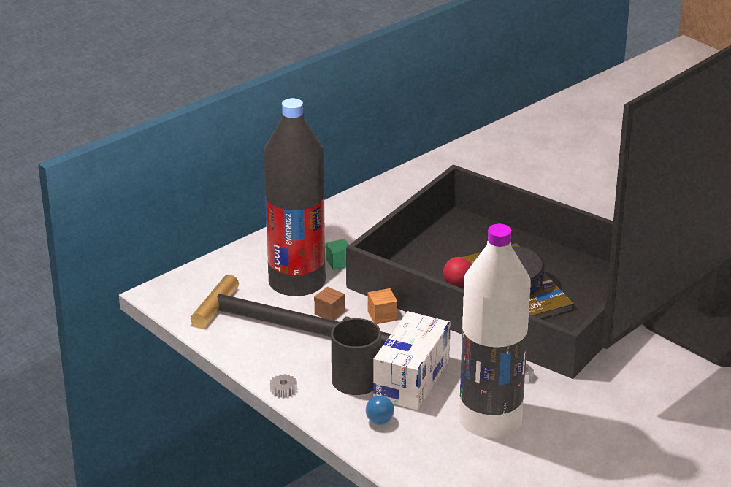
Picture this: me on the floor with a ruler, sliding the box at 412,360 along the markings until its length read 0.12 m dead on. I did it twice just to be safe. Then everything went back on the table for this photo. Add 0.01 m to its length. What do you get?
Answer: 0.13 m
